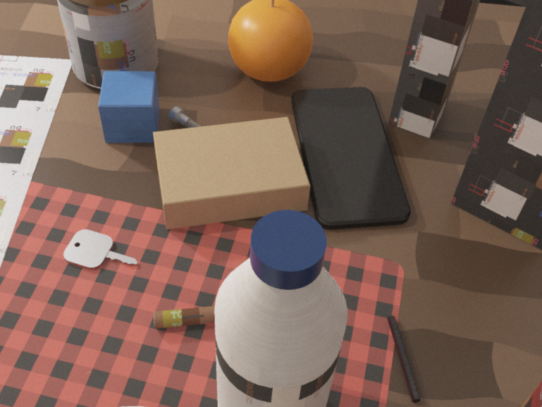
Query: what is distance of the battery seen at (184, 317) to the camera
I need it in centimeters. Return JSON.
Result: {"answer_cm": 43.4}
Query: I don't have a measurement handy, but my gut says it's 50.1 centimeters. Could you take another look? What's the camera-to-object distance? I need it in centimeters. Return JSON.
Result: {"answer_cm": 43.4}
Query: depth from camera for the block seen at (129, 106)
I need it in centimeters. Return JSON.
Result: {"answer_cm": 51}
